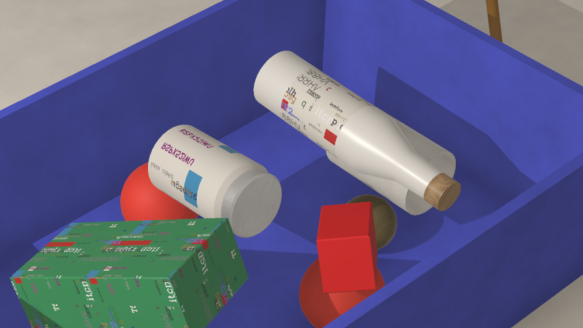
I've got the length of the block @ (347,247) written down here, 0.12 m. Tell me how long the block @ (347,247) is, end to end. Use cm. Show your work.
Physical size = 12.0 cm (given)
Answer: 12.0 cm
